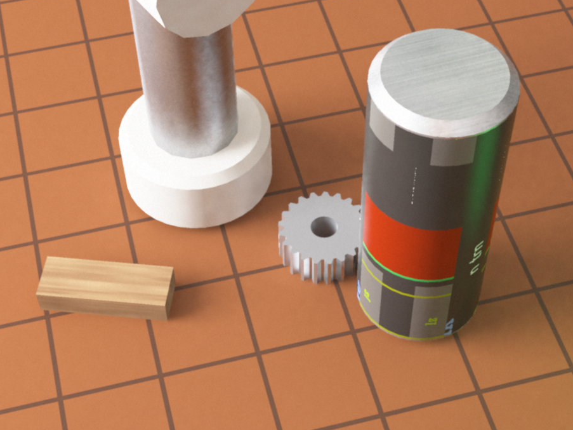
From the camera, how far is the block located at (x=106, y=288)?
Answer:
Its depth is about 19.8 inches.
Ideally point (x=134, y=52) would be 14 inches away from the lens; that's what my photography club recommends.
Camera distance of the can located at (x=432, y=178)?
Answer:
That's 16.2 inches.
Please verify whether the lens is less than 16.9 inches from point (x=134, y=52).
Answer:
No.
